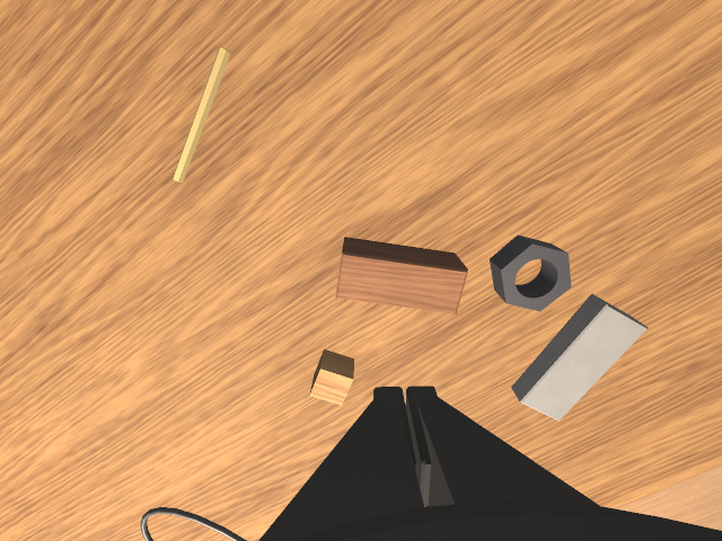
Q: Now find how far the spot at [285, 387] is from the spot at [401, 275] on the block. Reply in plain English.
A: Looks like 5.2 inches.
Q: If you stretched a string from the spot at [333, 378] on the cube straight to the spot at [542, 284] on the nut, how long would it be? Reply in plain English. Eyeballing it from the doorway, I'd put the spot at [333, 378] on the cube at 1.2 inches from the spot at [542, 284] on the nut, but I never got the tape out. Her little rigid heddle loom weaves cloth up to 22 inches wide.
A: It's about 5.7 inches.
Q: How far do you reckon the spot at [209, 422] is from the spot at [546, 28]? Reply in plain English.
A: I'd say 13.1 inches.
